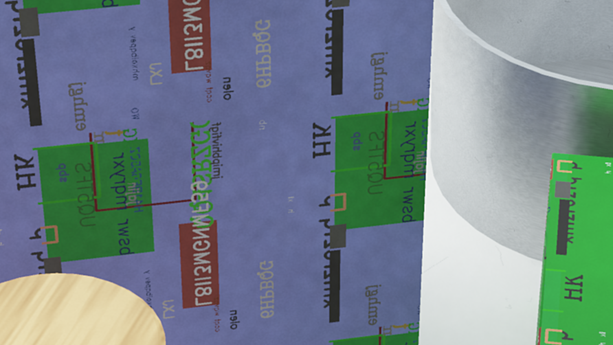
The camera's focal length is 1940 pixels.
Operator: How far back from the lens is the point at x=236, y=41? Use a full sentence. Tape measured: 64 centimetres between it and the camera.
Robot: The camera sees the point at x=236, y=41 at a depth of 64 centimetres.
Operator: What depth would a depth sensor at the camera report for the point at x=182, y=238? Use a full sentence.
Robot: The distance between the lens and the point at x=182, y=238 is 68.4 centimetres.
